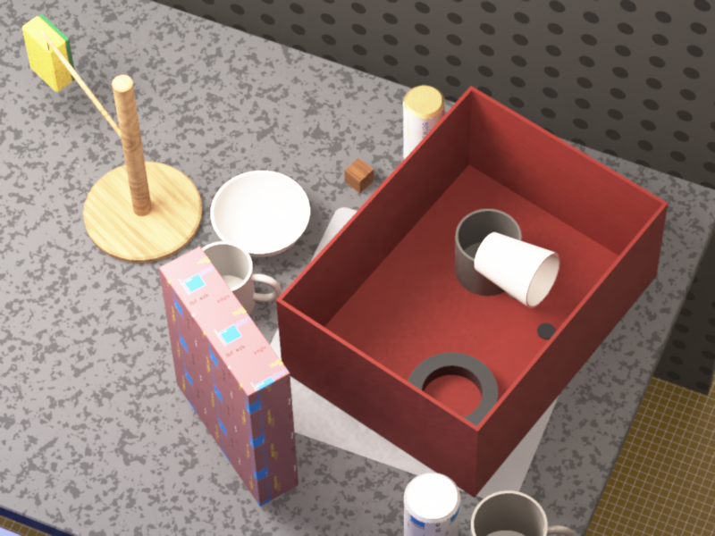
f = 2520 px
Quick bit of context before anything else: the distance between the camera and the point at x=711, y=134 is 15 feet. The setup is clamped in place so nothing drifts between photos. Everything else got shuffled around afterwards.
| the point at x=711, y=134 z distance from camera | 15 feet |
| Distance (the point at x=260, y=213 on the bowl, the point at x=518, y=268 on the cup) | 1.8 feet |
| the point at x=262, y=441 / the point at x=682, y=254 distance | 2.9 feet |
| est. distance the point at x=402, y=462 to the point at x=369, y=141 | 2.1 feet |
